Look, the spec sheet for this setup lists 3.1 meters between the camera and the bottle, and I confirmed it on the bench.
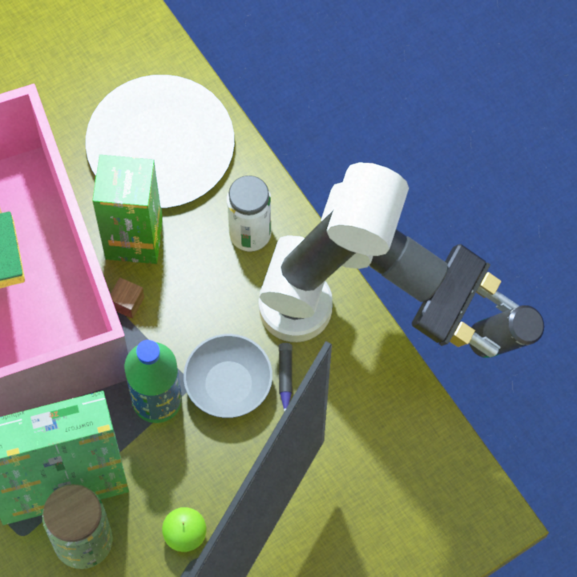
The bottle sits 3.1 meters from the camera.
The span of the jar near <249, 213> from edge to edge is 0.07 meters.
